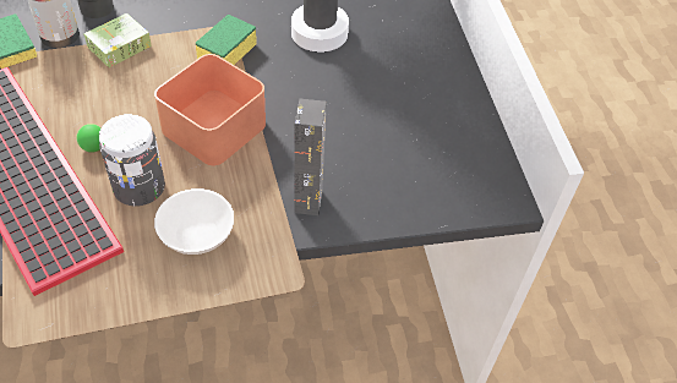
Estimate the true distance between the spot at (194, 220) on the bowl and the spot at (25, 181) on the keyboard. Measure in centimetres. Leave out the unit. 25.6
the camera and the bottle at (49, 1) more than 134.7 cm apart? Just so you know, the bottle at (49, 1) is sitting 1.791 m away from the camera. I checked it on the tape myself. yes
